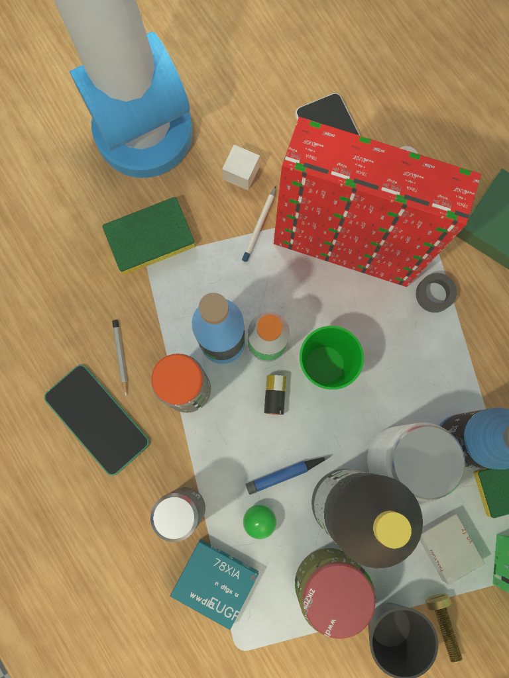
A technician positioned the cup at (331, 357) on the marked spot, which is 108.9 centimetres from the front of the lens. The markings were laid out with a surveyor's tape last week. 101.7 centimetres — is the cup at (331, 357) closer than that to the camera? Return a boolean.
False
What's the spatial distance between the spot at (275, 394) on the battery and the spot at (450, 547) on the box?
Roughly 33.7 centimetres
